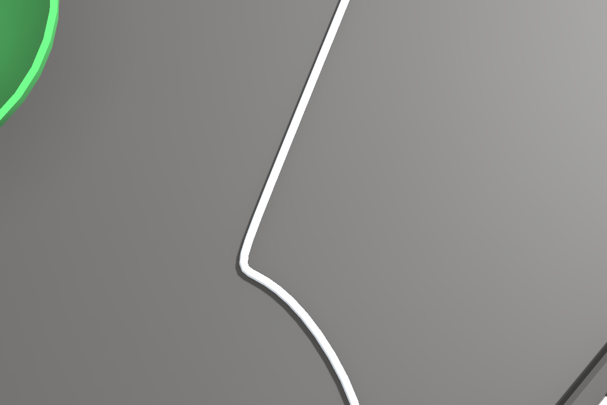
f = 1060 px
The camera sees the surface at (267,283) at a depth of 43.6 centimetres.
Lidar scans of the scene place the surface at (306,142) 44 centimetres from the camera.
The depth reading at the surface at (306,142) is 44 centimetres.
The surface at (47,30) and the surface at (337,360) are 17 centimetres apart.
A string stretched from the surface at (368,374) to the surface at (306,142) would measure 9.8 centimetres.
